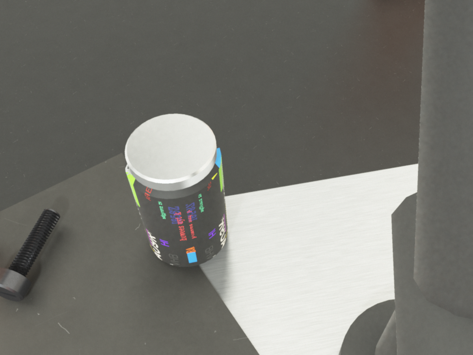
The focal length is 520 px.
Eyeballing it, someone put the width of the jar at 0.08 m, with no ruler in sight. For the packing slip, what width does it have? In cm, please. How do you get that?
Depth ≈ 47.8 cm
Edge pixels: (136, 204), (223, 175)
Size in pixels = √((223 − 136)² + (204 − 175)²) = 92 px
True size = depth × size in pixels ÷ focal length = 47.8 × 92 ÷ 520 = 8.5 cm
